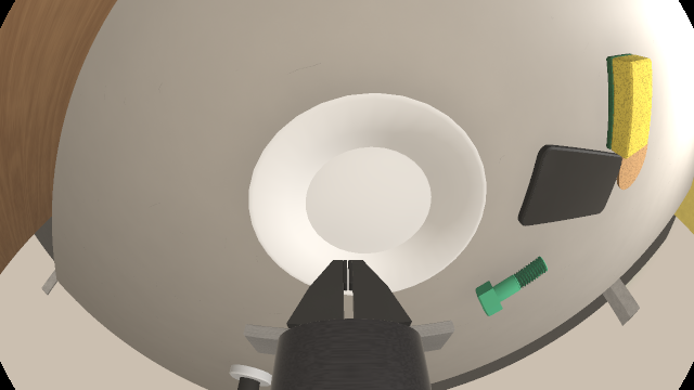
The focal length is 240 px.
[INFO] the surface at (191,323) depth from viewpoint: 26.8 centimeters
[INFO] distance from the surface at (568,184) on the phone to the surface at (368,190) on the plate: 17.8 centimeters
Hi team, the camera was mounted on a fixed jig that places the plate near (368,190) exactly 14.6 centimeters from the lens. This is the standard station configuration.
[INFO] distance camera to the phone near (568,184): 14 centimeters
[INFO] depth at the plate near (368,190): 14.6 centimeters
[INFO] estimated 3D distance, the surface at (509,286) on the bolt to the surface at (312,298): 20 centimeters
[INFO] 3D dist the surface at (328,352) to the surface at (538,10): 20.9 centimeters
